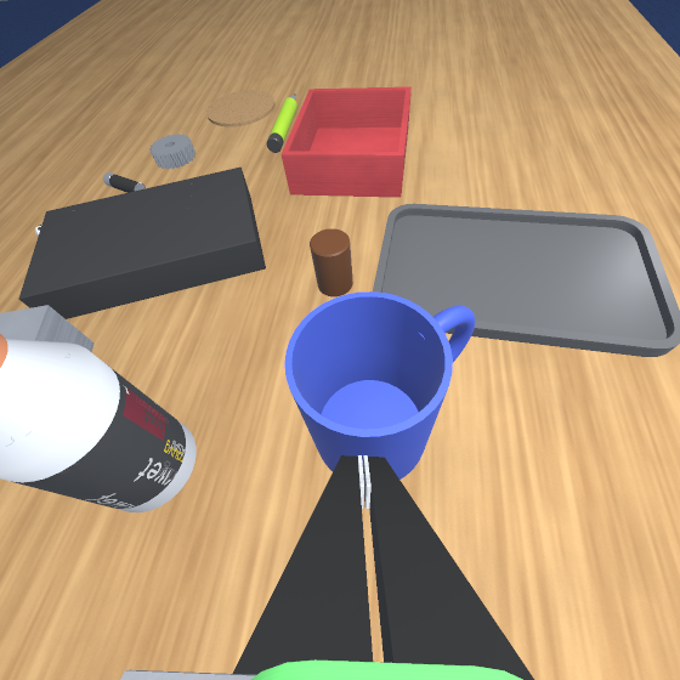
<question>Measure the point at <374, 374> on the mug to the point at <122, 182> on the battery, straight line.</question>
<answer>About 349 millimetres.</answer>
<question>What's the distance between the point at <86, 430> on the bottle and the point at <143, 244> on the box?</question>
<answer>About 197 millimetres.</answer>
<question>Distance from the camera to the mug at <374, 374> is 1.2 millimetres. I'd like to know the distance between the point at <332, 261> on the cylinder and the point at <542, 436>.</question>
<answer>About 174 millimetres.</answer>
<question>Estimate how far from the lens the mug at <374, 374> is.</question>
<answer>That 1.2 millimetres doesn't fit this picture. I'd estimate 232 millimetres.</answer>
